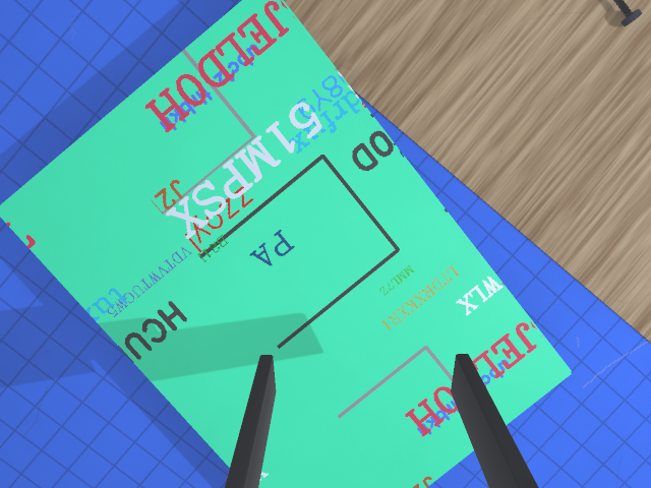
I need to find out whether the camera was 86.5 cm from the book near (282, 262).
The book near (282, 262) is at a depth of 15.5 cm.
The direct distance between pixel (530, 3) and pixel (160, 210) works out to 18.9 cm.
